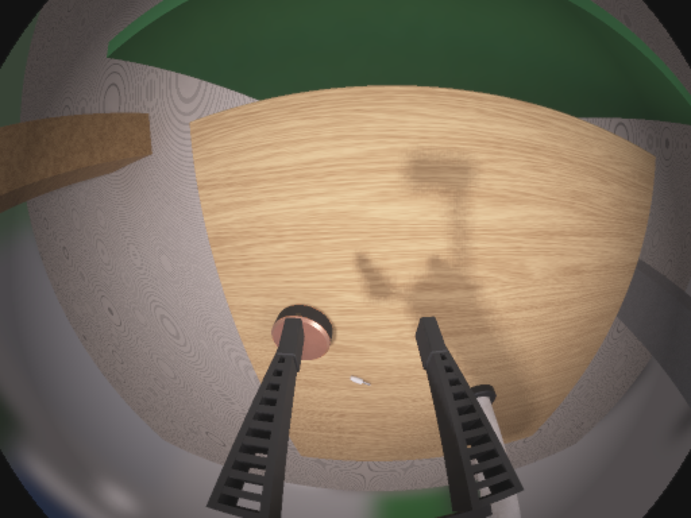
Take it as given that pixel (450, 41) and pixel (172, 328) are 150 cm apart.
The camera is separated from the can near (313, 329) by 22.8 cm.
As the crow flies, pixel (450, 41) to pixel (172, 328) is 150 cm.
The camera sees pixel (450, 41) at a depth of 14.5 cm.
